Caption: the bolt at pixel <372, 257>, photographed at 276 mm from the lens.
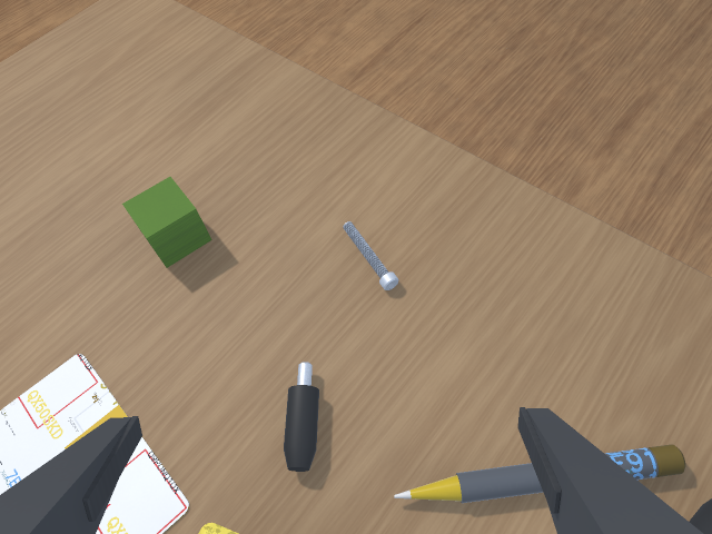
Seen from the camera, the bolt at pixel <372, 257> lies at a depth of 276 mm.
